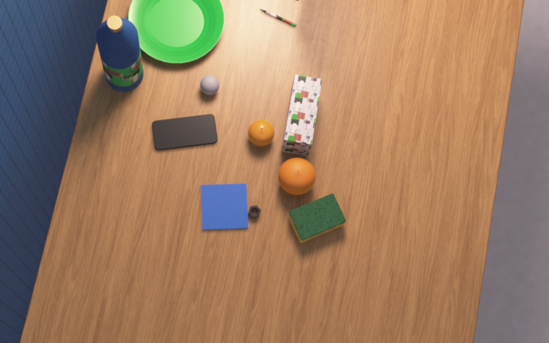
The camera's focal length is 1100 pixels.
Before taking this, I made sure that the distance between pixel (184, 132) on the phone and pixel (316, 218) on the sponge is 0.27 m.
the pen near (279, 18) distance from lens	1.94 m.
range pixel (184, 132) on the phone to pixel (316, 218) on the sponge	0.27 m.
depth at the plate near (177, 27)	1.93 m.
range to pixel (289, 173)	1.82 m.
